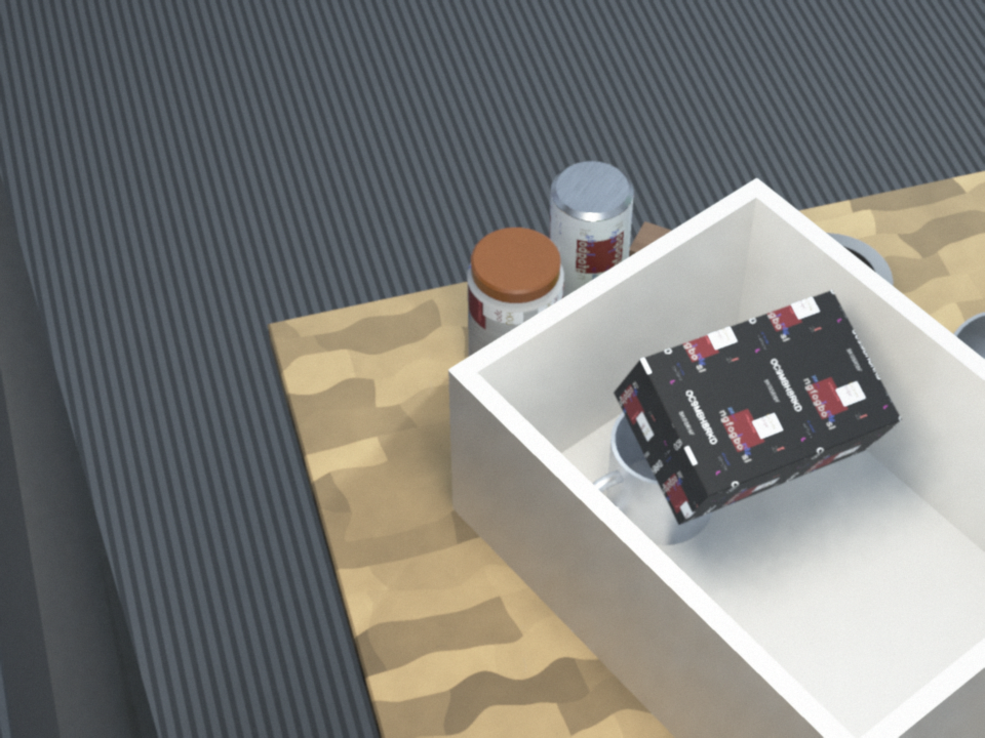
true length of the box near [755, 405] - 17 centimetres
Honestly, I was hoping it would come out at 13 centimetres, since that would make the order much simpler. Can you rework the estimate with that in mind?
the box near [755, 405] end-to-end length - 17 centimetres
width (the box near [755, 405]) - 12 centimetres
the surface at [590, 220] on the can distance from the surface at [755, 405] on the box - 26 centimetres
